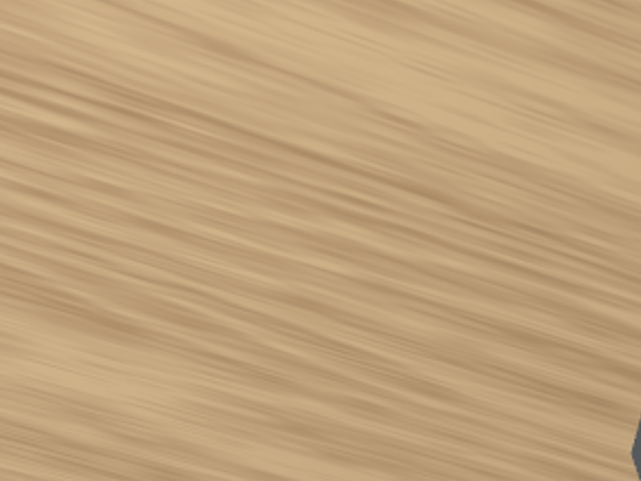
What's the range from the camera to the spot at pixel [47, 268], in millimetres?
403mm
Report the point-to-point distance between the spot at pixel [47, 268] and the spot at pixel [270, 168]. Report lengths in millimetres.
99mm
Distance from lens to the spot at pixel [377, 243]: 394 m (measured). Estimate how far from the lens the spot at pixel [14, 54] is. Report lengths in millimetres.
348mm
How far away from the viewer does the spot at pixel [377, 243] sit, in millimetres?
That 394 m doesn't fit this picture. I'd estimate 394mm.
